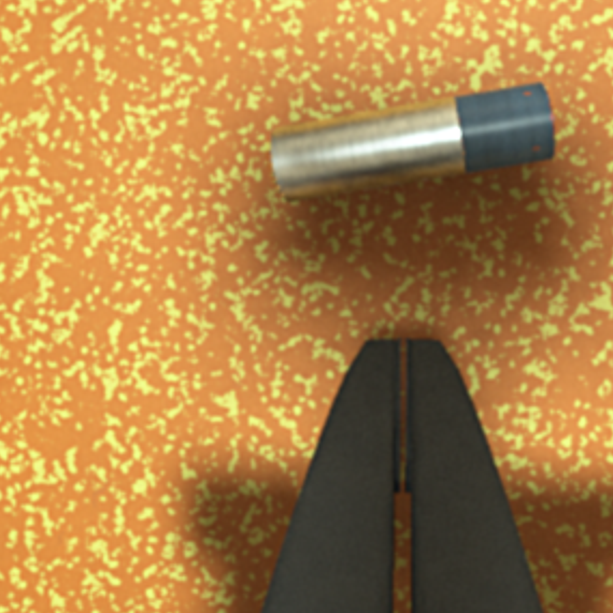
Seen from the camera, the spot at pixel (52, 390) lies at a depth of 146 mm.
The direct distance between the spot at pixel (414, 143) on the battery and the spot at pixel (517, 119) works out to 18 mm.
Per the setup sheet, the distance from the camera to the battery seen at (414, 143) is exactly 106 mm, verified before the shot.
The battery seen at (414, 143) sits 106 mm from the camera.
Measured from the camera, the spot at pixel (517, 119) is 101 mm away.
